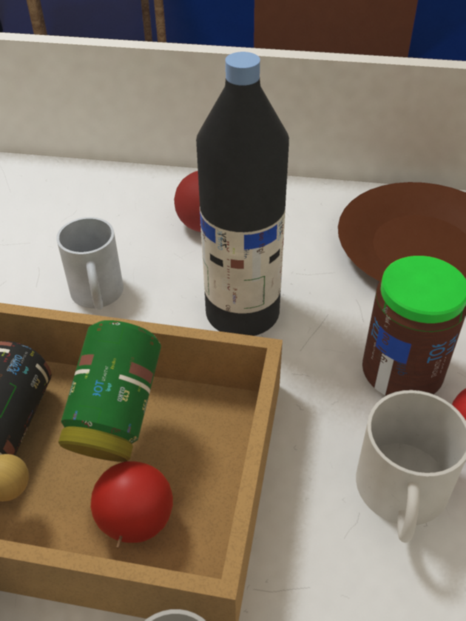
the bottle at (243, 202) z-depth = 65.4 cm
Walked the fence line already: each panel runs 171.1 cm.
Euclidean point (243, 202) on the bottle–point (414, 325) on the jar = 19.7 cm
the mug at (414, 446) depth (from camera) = 68.5 cm
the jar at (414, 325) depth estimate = 64.4 cm
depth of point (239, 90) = 60.3 cm
